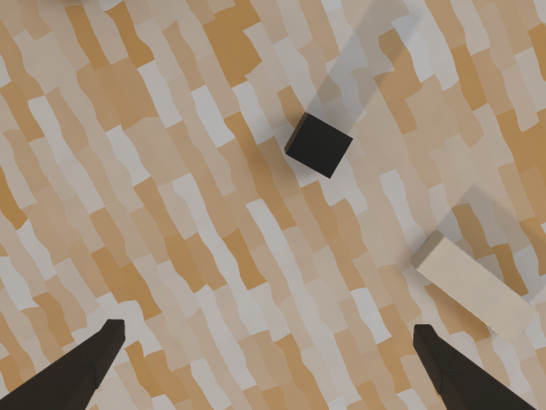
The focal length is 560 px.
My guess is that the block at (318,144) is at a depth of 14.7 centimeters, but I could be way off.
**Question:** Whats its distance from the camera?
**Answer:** 29.6 centimeters

